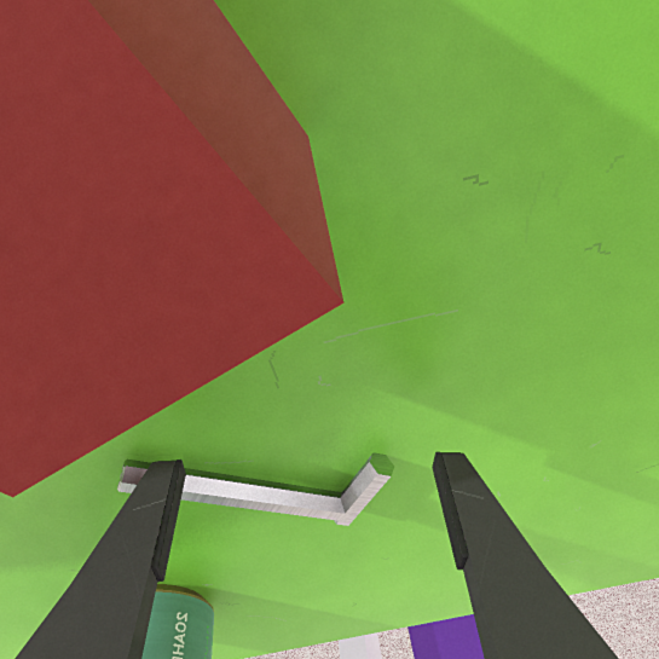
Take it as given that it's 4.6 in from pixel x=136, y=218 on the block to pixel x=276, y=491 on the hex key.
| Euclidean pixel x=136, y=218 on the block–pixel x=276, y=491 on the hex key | 4.6 in |
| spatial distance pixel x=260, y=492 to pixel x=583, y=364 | 3.7 in |
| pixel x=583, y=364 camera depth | 5.1 in |
